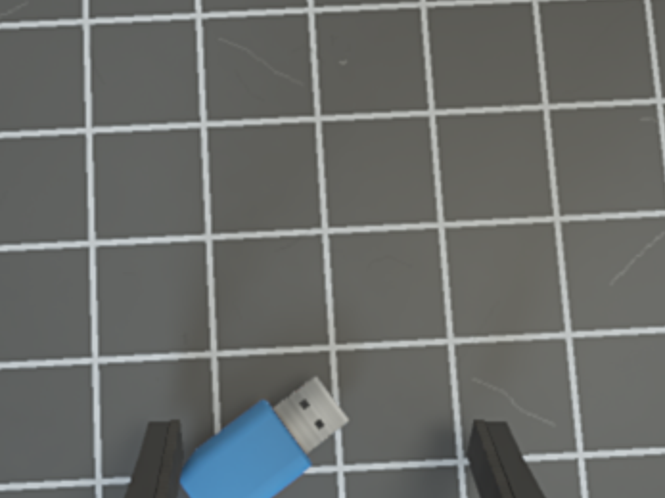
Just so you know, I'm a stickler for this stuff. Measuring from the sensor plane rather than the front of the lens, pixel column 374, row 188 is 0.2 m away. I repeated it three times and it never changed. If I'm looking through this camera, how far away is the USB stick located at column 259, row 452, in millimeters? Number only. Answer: 171
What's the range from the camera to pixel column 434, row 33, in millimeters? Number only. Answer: 210
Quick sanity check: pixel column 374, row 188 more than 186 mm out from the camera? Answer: Yes.
